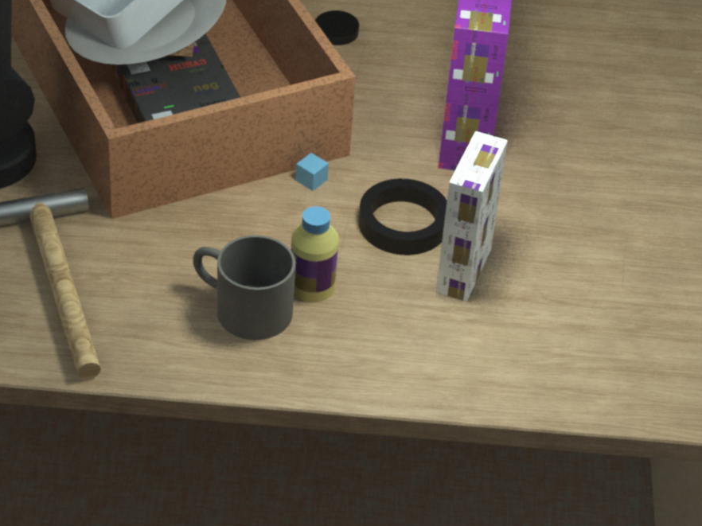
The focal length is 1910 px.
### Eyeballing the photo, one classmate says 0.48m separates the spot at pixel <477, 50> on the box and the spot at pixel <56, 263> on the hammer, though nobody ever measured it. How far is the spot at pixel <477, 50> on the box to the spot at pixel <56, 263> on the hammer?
0.53m

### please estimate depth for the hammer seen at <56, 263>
2.09m

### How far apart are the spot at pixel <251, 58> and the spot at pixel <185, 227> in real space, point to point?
0.32m

